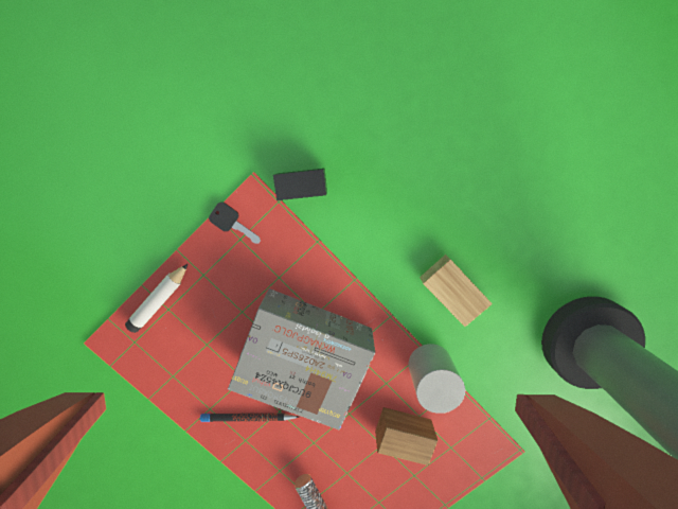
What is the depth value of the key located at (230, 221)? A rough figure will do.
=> About 41 centimetres
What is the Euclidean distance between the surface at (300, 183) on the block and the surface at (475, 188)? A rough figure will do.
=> About 16 centimetres
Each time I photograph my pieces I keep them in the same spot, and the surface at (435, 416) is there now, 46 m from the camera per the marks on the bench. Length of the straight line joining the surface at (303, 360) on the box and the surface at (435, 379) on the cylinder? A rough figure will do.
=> About 12 centimetres
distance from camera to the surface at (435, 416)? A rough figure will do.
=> Roughly 46 centimetres. The 46 m figure must have the wrong number or unit.
